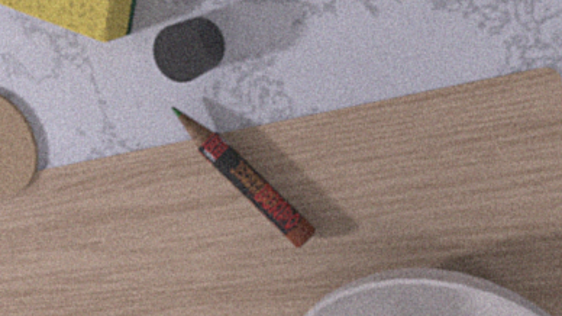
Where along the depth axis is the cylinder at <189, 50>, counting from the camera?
About 13.2 in.
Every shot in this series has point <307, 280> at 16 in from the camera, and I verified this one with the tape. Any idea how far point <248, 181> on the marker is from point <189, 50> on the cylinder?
About 3.7 in.
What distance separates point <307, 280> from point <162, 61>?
About 7.2 in.
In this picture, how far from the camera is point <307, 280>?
16 in.
